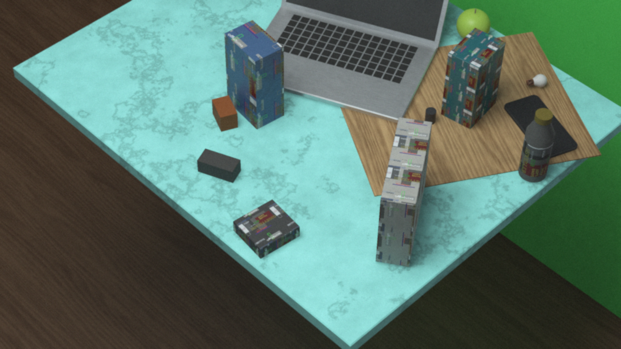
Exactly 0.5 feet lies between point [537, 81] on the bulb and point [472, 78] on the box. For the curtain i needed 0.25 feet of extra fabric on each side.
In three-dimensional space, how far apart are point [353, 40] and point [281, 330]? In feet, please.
Straight line: 2.2 feet.
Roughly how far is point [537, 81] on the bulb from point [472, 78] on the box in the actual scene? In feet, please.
Using the given value, 0.5 feet.
